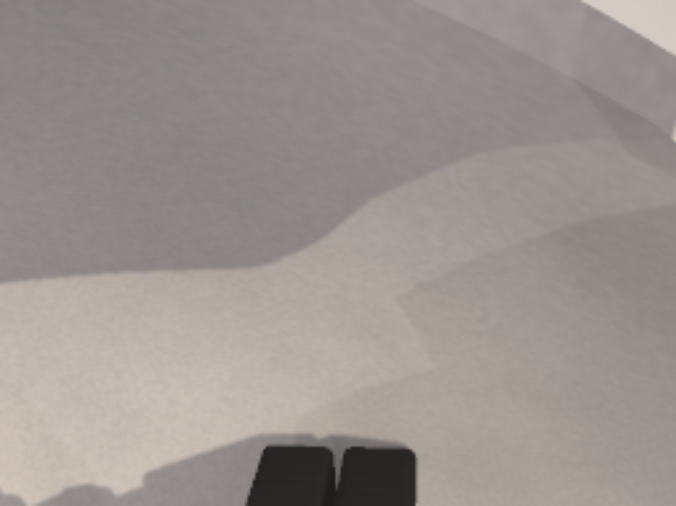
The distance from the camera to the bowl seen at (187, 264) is 6.5 centimetres.
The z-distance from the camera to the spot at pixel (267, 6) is 3 centimetres.
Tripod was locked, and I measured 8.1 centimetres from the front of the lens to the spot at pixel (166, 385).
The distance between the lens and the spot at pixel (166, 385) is 8.1 centimetres.
